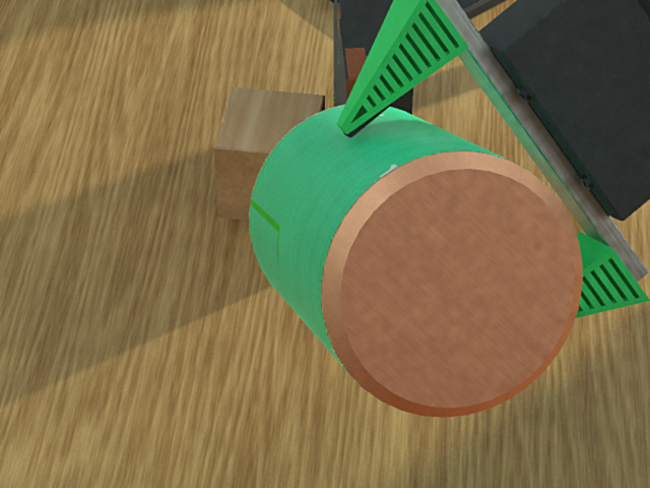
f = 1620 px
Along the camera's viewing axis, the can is 429 mm out.
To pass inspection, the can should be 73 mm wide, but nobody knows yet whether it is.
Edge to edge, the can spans 72 mm.
